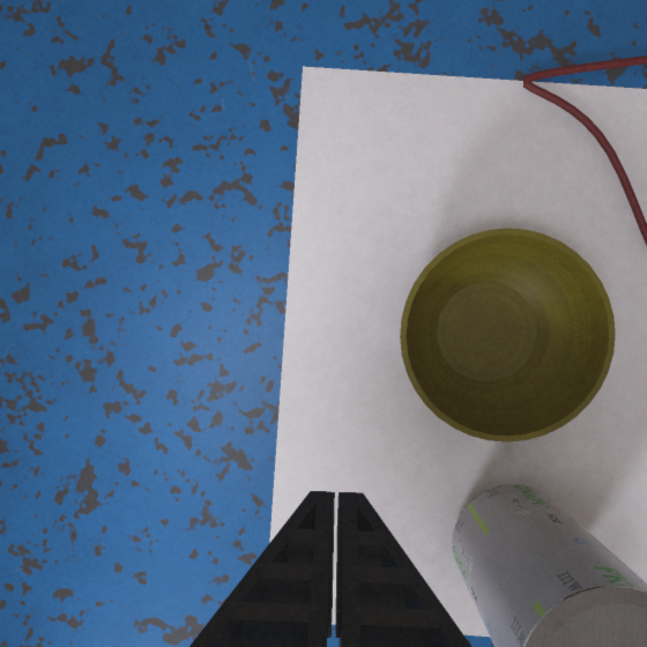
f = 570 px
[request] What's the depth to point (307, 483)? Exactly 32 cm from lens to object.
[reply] 32 cm
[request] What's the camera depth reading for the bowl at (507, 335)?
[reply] ~31.1 cm
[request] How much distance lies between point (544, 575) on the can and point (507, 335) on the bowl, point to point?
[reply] ~13 cm
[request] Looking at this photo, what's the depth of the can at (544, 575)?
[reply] ~21.9 cm
